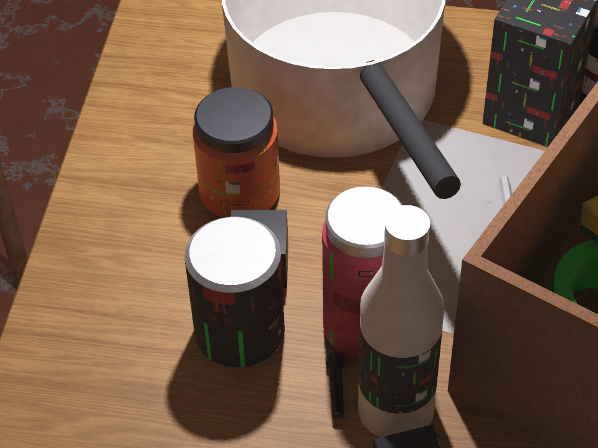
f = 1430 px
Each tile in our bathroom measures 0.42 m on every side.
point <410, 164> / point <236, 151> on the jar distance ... 0.19 m
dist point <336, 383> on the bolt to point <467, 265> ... 0.18 m
